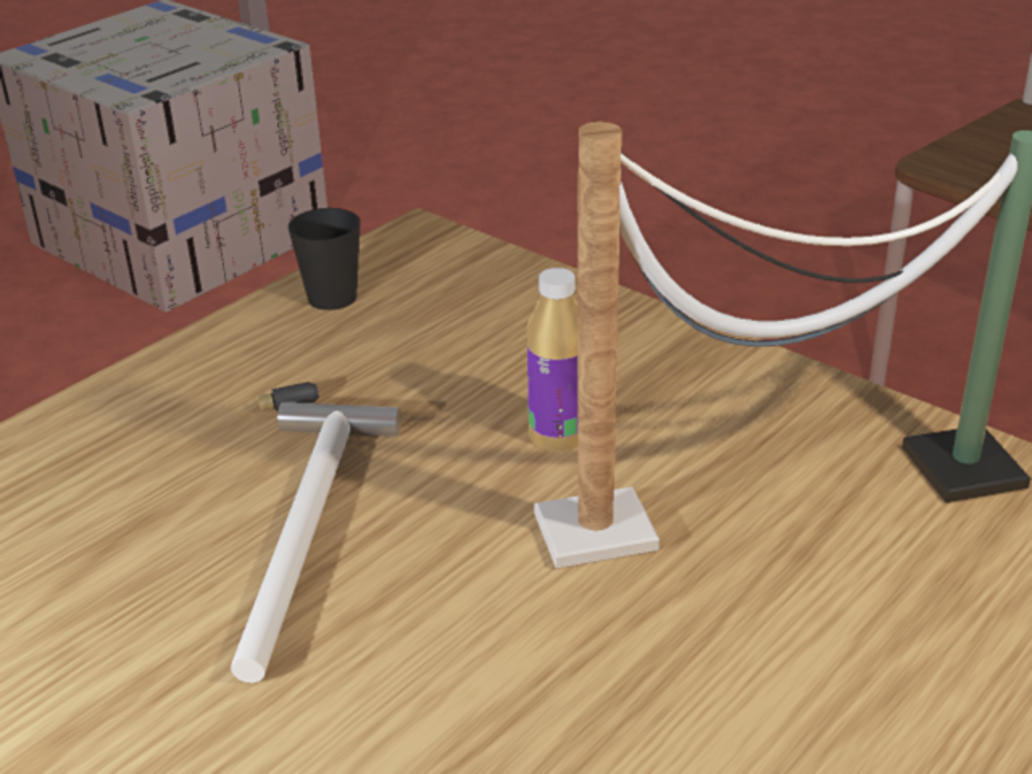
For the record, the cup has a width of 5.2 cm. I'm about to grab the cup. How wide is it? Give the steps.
Physical span ≈ 5.2 cm, as given
So the width is 5.2 cm.
